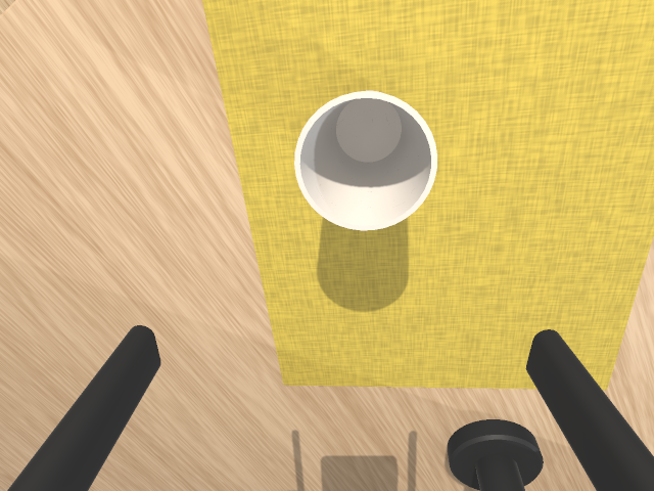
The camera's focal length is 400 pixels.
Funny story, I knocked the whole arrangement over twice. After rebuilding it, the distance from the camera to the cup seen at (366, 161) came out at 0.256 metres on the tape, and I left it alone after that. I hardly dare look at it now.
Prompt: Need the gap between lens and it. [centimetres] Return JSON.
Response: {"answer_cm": 25.6}

